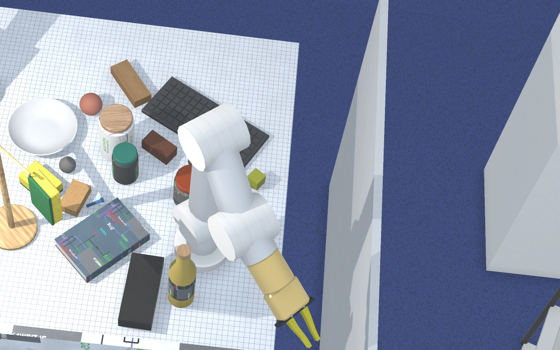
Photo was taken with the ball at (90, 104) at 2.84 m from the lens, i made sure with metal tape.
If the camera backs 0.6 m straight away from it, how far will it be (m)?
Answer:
3.44 m
